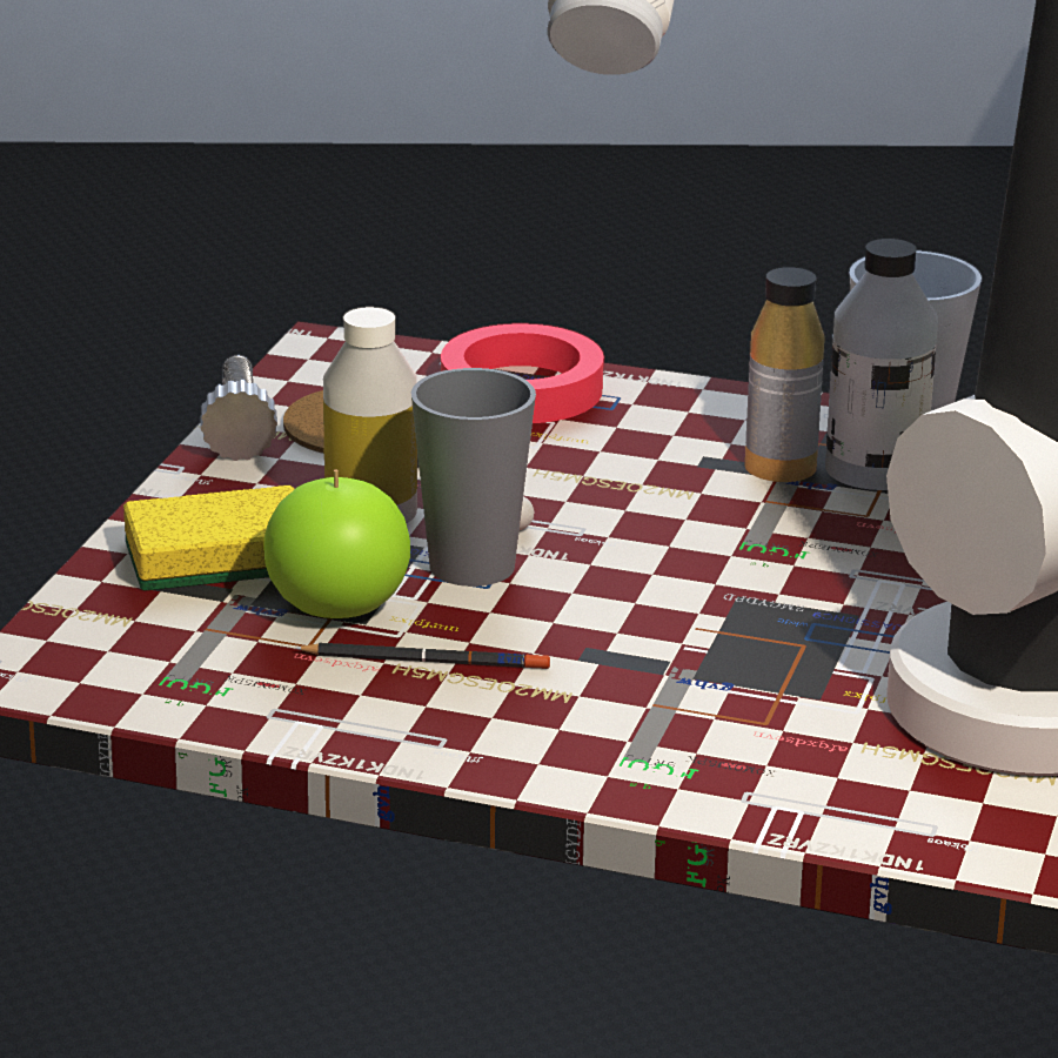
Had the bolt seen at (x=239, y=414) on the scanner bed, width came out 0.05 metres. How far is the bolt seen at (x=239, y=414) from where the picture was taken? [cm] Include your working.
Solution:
Actual size = 5.0 cm (your figure)
Opposite edges: (201, 408), (274, 408)
Size in pixels = 274 - 201 = 73 px
Focal length ≈ 3140 px
Depth = focal length * actual size / size in pixels = 3140 * 5.0 / 73 = 215.1 cm
